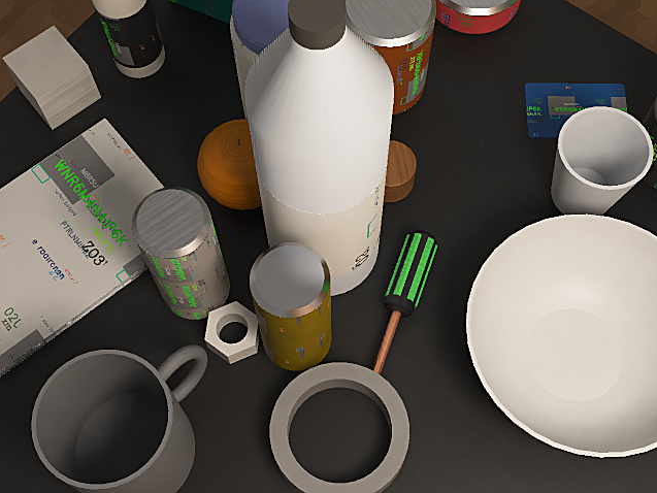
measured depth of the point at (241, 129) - 751 millimetres
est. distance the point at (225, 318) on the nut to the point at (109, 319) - 93 millimetres
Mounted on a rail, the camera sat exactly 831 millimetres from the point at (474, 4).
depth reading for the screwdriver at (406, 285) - 743 millimetres
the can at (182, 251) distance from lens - 638 millimetres
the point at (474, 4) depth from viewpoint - 831 millimetres
